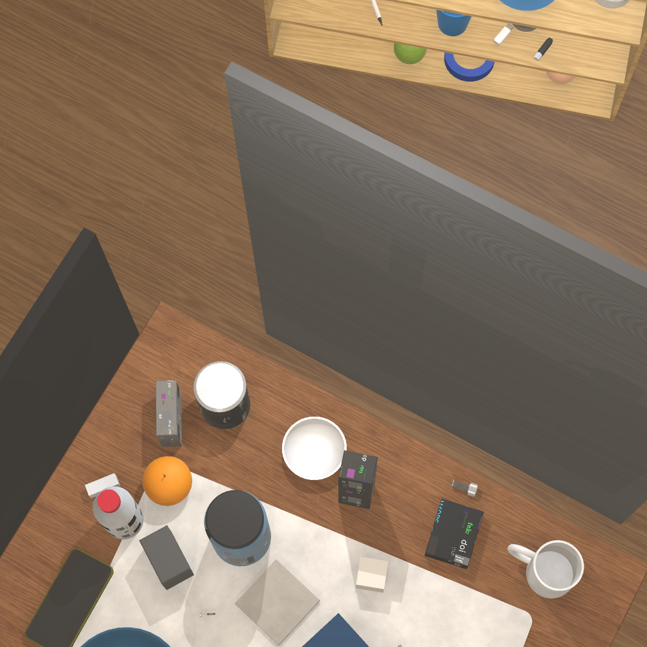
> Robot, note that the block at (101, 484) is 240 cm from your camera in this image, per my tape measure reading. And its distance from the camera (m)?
2.4 meters
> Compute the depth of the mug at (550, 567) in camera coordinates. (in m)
2.37 meters
